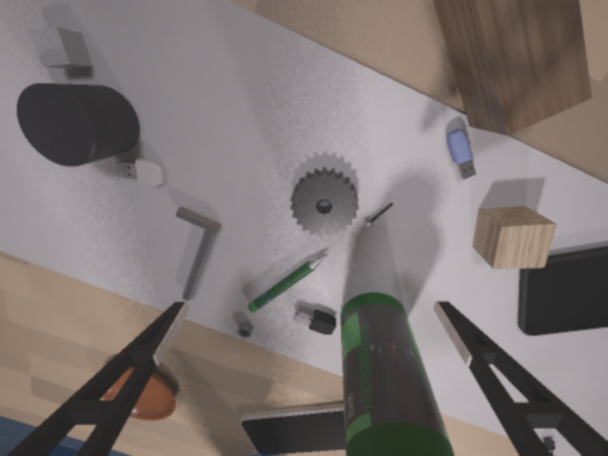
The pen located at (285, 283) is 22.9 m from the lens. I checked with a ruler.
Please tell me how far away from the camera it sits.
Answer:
22.9 m can't be right. It looks like about 22.9 cm.
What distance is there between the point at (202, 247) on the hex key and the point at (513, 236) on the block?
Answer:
Roughly 21.3 cm.
